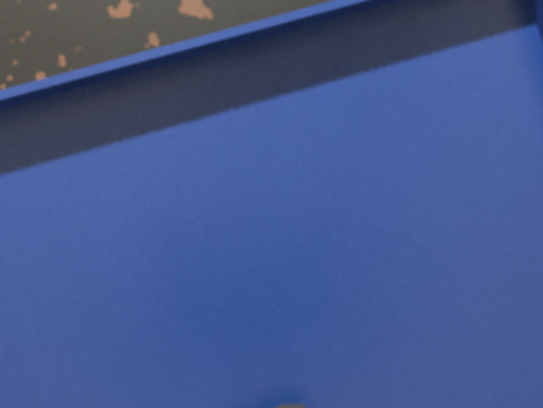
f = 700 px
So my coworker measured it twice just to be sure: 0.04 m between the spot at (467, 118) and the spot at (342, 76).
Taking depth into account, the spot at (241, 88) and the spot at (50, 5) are 0.06 m apart.
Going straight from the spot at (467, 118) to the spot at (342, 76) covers 0.04 m.
